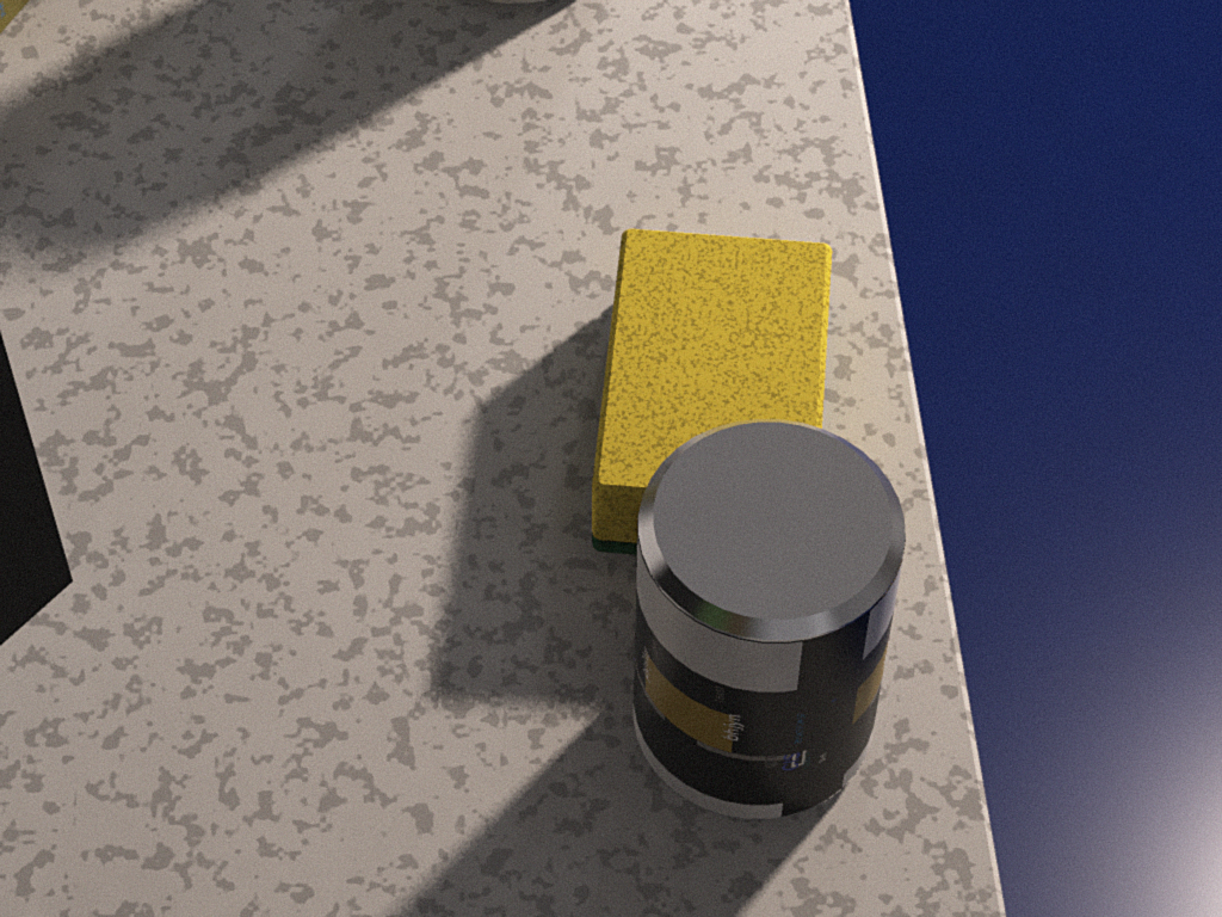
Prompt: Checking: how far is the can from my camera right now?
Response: 71cm

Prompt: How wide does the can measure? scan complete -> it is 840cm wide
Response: I think there's been a mix-up: it looks like 7.1cm, not 840cm.

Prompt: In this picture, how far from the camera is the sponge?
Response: 85.5cm

